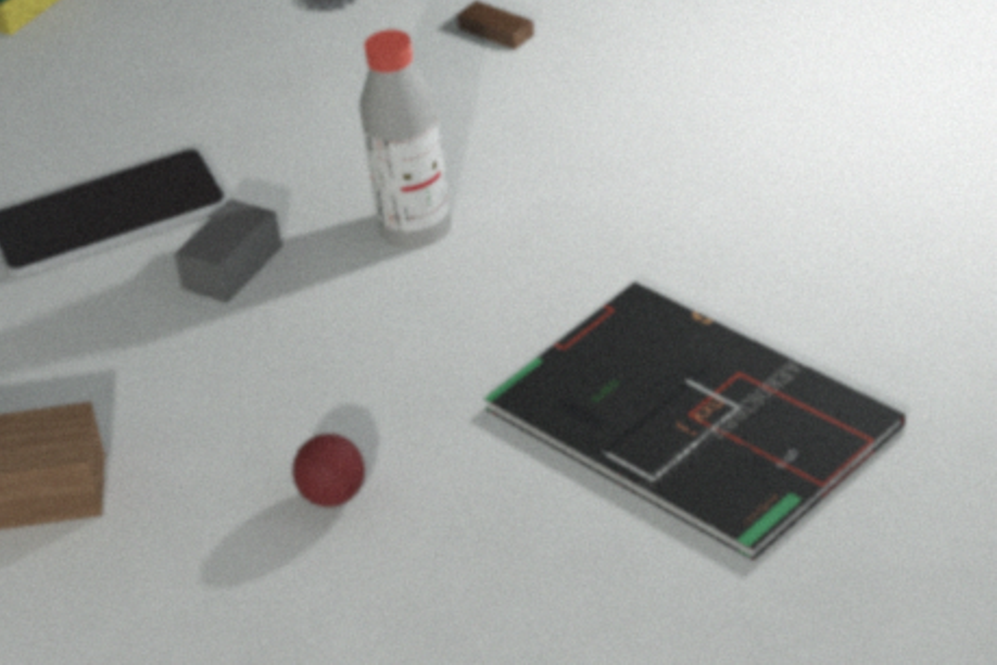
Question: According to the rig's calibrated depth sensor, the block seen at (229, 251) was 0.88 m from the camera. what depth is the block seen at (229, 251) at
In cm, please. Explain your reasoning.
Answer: Depth ~ 88.0 cm (from the question)
There's nothing to calculate: the depth is 88.0 cm.
